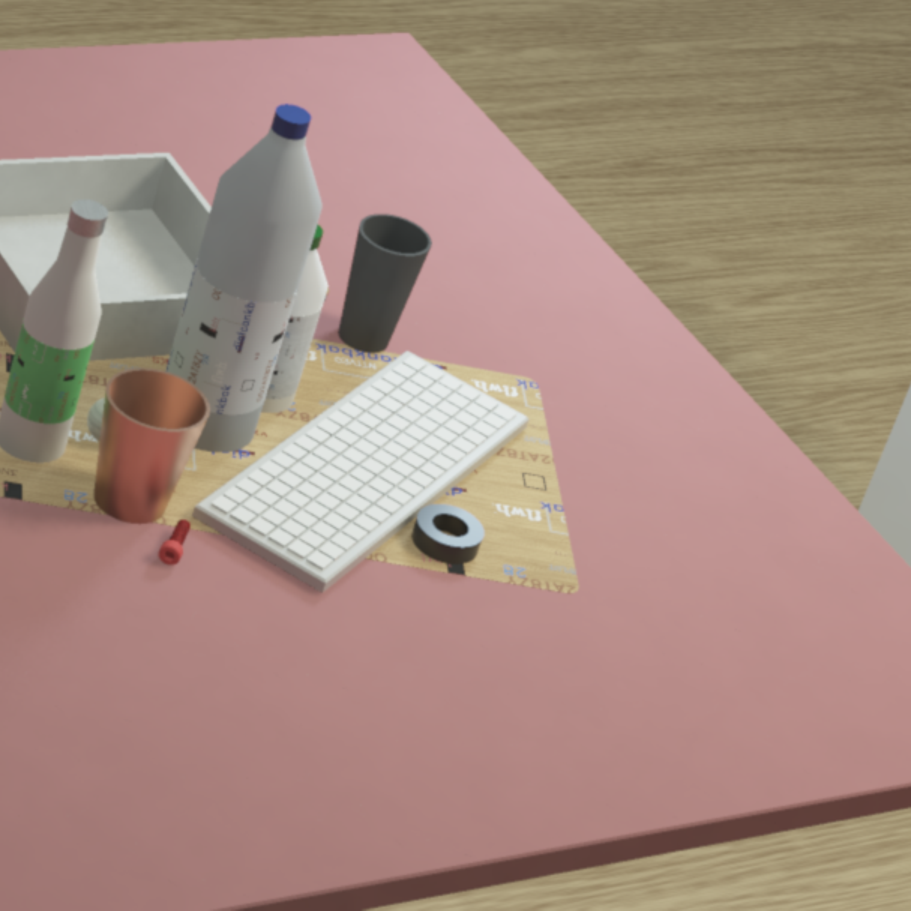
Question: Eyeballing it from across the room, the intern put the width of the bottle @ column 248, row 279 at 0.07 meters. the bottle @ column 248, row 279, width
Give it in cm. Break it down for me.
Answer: Depth ~ 295.8 cm
Opposite edges: (195, 262), (296, 291)
Span in the image = sqrt((296 - 195)**2 + (291 - 262)**2) = 105 px
Focal length ~ 3580 px
Actual span = depth * span in the image / focal length = 295.8 * 105 / 3580 = 8.7 cm
